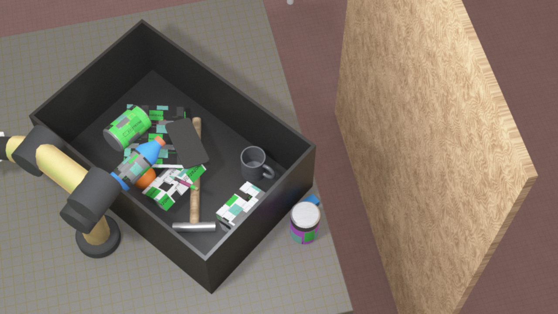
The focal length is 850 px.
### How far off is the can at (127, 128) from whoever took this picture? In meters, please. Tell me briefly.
It's about 2.17 m away.

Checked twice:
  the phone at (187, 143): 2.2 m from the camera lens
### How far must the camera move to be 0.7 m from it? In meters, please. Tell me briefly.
That would be 1.5 m.

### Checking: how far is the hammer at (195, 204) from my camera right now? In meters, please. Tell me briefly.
2.22 m from the camera.

